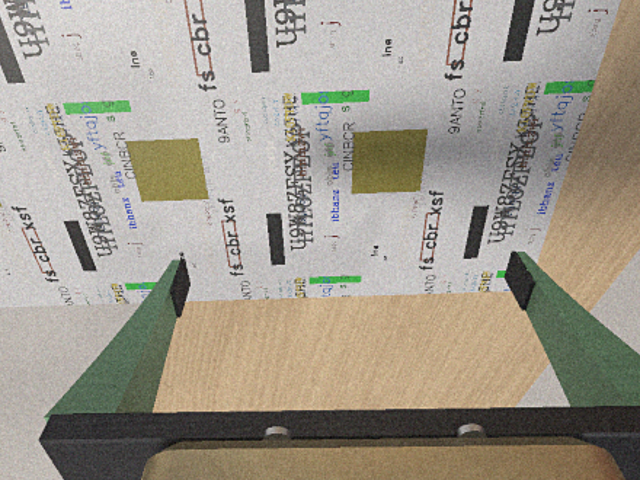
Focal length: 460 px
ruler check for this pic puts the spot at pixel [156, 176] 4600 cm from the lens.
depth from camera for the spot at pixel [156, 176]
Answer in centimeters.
That 4600 cm doesn't fit this picture. I'd estimate 20.2 cm.
